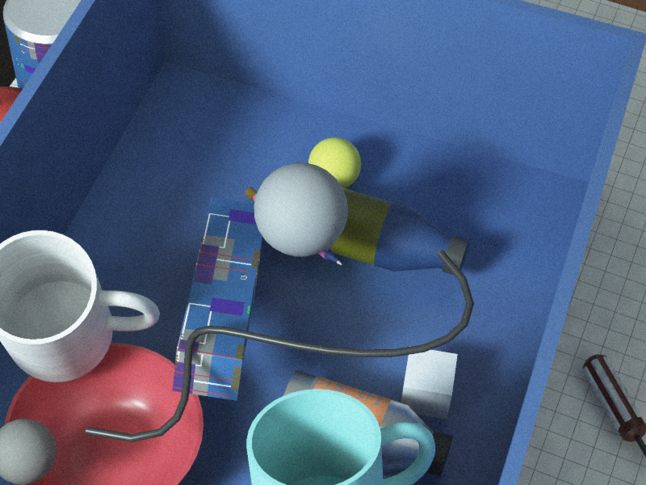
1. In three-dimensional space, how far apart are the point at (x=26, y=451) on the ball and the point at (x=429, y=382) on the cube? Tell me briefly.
About 29 cm apart.
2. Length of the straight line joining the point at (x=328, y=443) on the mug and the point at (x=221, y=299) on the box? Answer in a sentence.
My estimate is 14 cm.
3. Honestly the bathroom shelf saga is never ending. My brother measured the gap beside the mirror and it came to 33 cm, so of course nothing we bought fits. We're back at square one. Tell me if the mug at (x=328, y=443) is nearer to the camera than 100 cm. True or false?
True.
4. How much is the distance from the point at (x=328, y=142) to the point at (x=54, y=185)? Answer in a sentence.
It comes to 22 cm.
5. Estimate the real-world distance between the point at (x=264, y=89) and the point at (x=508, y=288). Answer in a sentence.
I get 28 cm.
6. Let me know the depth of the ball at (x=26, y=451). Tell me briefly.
88 cm from the camera.
